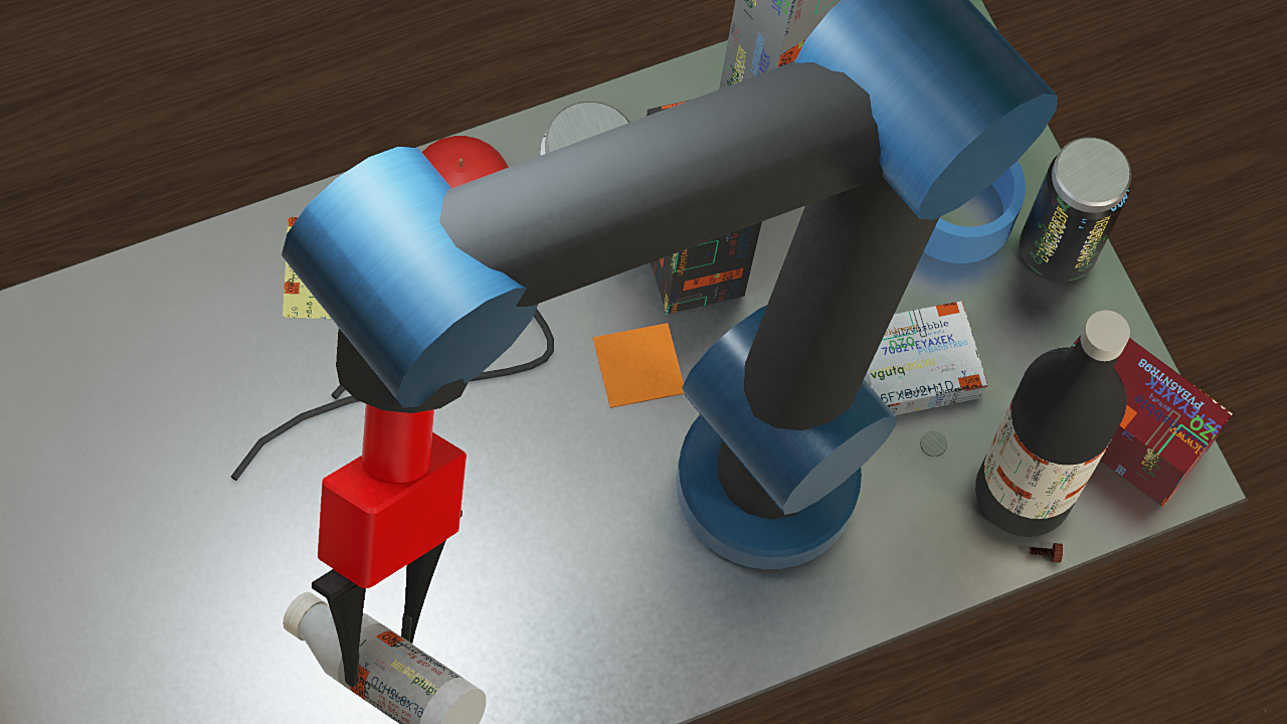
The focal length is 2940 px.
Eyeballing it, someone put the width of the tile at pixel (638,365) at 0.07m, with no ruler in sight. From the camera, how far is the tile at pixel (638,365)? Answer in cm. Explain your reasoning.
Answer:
Actual span: about 5.8 cm
Endpoints: (602, 372), (676, 358)
Apparent span = sqrt((676 - 602)^2 + (372 - 358)^2) = 75 px
Distance = focal length * actual span / apparent span = 2940 * 5.8 / 75 = 227.4 cm
